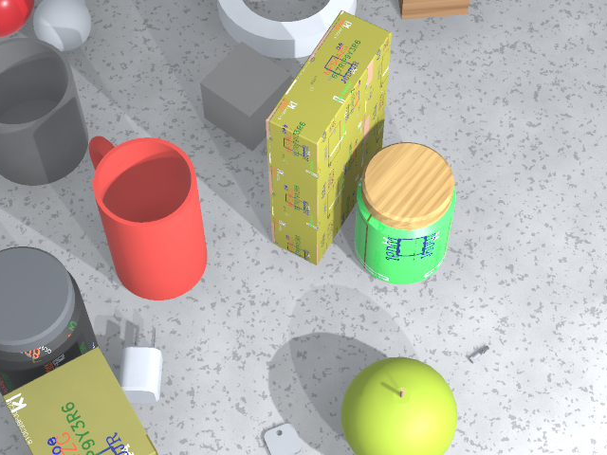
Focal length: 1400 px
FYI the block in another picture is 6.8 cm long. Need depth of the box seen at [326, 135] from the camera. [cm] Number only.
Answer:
85.5
